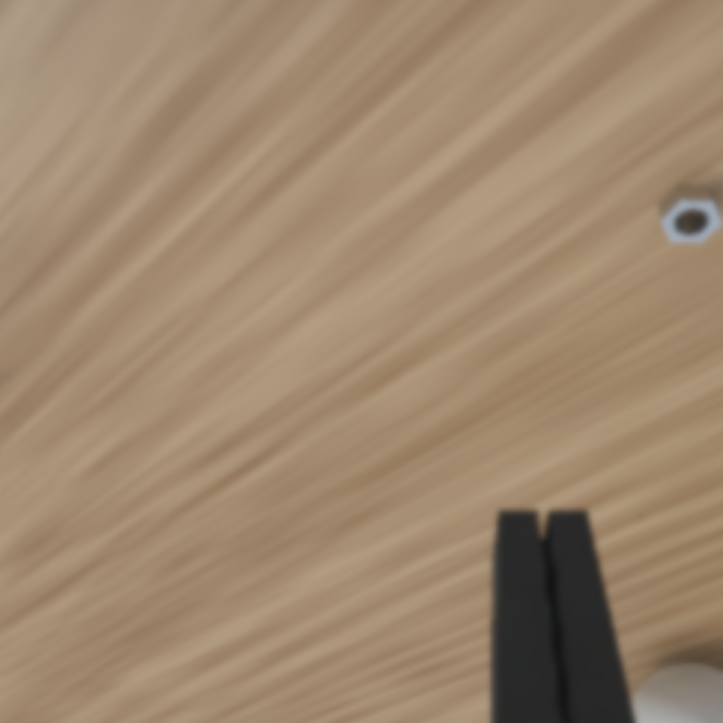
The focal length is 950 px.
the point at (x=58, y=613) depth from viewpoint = 12.5 inches.
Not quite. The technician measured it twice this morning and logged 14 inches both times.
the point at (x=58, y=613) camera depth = 14 inches.
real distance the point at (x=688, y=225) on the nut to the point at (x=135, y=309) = 5 inches.
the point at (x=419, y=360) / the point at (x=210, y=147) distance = 3 inches.
